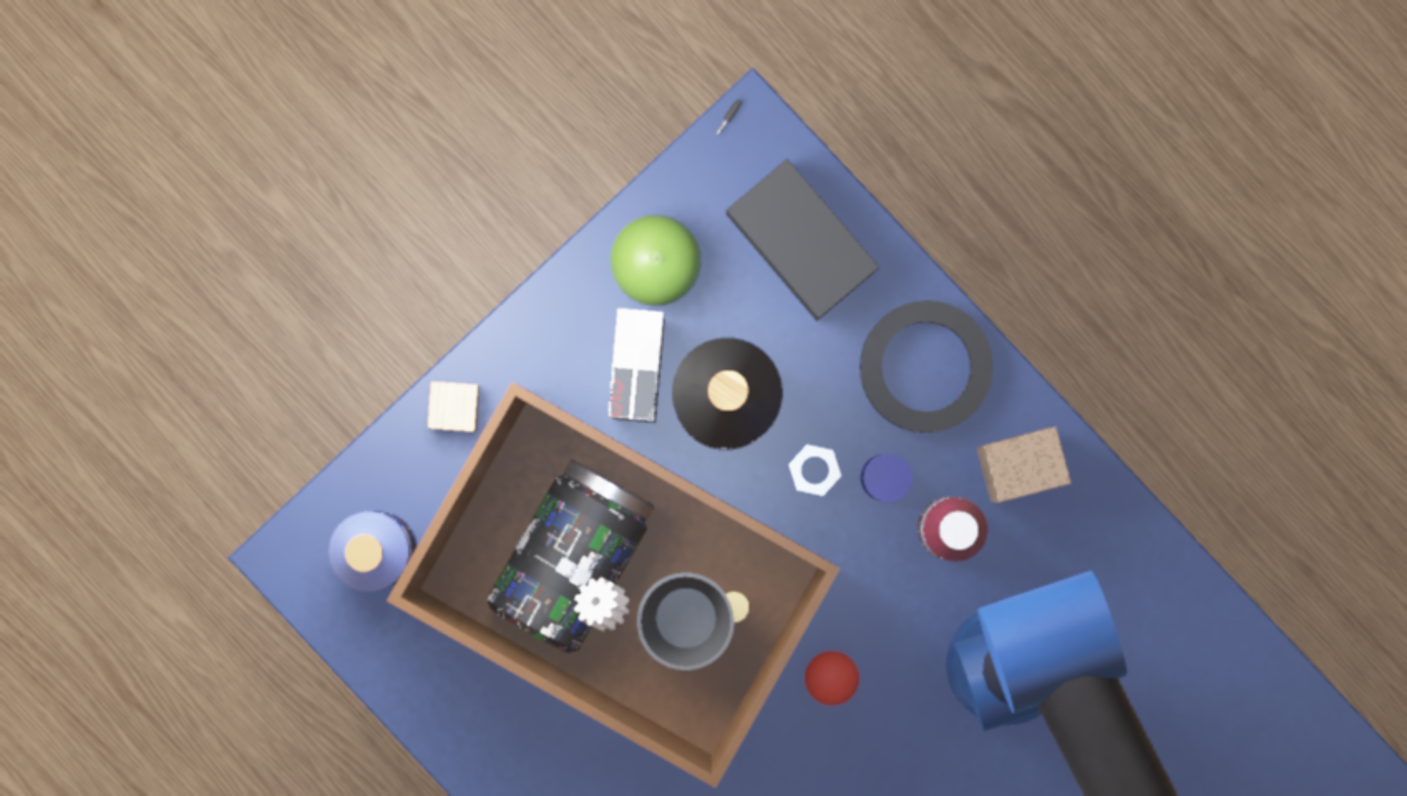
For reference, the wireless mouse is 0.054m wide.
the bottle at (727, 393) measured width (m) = 0.09
